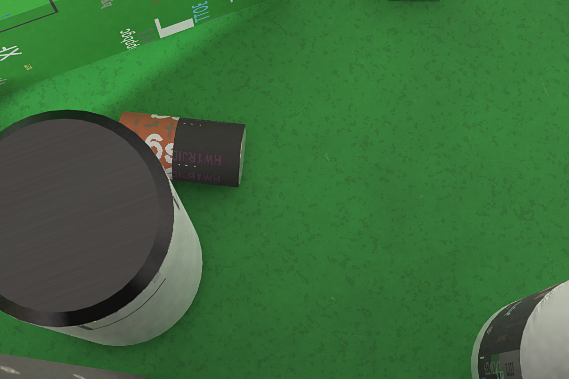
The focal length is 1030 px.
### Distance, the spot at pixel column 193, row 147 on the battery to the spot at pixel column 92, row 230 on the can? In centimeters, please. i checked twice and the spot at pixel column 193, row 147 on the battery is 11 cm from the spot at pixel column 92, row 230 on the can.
You said it's 11 cm.

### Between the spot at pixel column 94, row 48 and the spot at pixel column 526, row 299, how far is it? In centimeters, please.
20 cm

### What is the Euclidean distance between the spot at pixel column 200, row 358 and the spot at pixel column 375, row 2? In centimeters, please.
Straight line: 16.9 cm.

